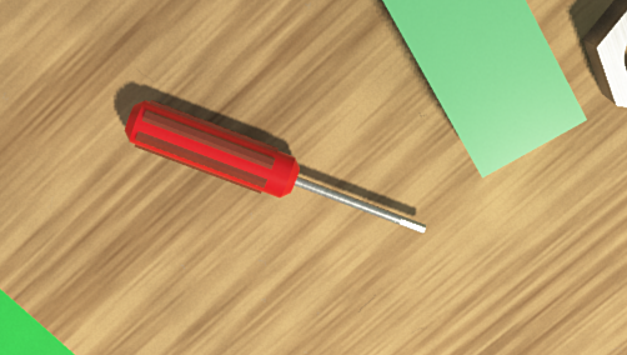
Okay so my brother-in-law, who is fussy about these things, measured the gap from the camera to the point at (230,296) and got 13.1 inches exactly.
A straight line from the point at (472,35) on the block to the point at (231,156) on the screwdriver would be 3.2 inches long.
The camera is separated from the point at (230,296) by 13.1 inches.
